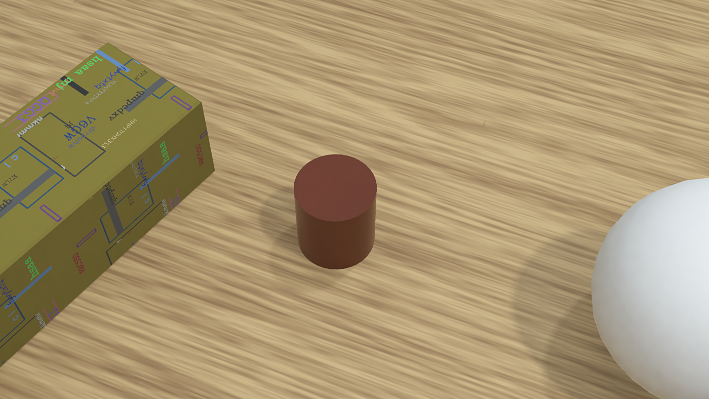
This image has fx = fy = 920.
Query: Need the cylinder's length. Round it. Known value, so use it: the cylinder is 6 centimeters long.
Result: The answer is 6 centimeters.
